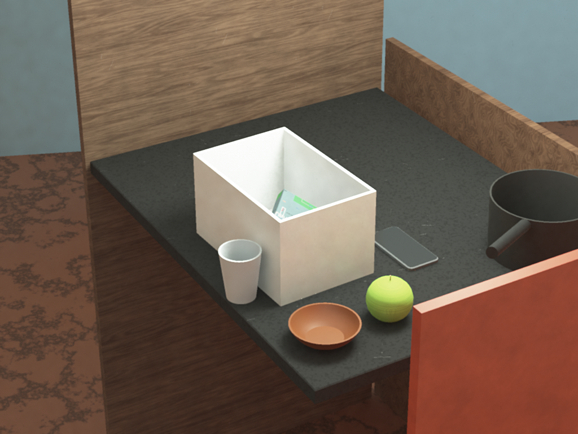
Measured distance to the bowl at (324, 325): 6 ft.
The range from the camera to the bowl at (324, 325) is 6 ft.
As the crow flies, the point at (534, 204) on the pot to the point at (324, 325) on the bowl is 1.4 ft.
